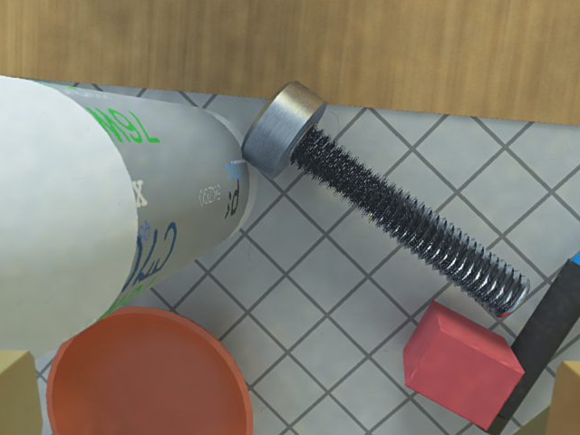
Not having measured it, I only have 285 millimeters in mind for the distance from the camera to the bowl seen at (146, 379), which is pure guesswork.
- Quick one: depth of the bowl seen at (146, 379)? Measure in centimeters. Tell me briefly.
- It's about 26.5 cm away.
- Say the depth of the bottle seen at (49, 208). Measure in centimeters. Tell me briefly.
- I'd estimate 10.1 cm.
